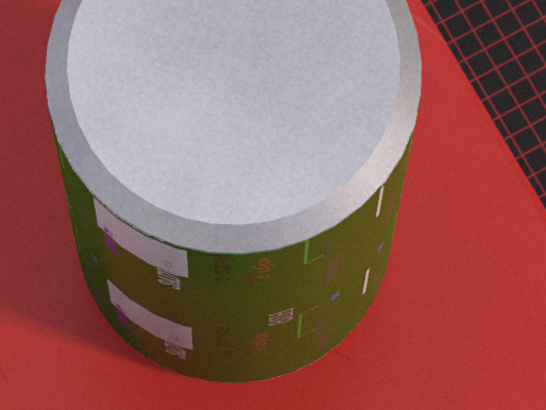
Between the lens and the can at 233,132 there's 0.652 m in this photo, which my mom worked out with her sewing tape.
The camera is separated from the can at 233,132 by 0.652 m.
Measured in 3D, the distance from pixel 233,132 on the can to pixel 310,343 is 0.119 m.
